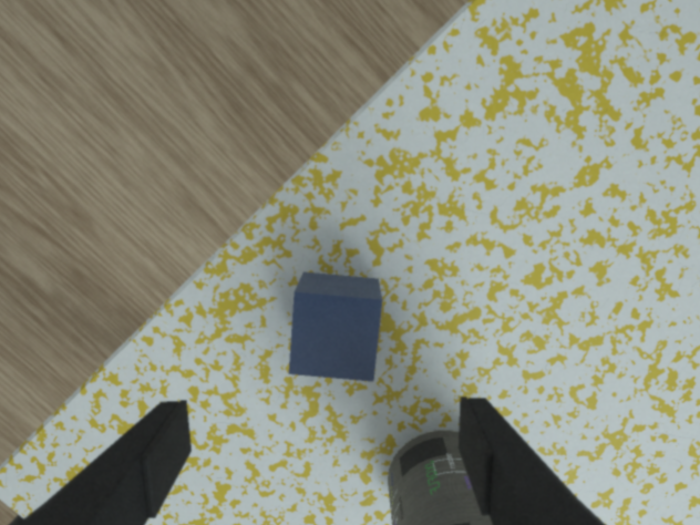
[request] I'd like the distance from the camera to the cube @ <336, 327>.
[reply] 19.3 cm.
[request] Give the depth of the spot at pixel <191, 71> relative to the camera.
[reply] 86.8 cm.
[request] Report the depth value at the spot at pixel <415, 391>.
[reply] 23.5 cm.
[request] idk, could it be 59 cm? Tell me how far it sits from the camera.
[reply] 23.5 cm.
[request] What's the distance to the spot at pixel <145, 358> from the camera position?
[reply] 23.3 cm.
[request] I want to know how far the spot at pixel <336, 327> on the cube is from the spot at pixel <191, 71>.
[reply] 81.5 cm.
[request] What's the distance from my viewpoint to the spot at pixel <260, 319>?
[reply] 22.8 cm.
